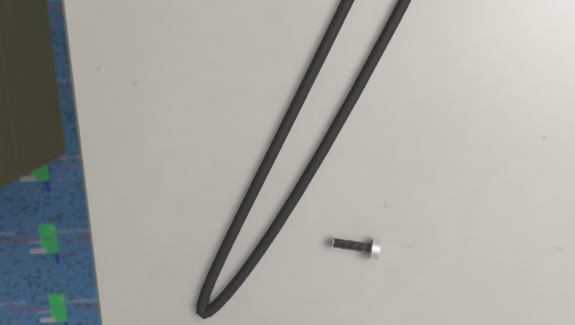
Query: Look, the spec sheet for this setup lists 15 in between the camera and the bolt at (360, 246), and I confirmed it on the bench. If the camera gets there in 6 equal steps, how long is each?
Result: 2.5 in
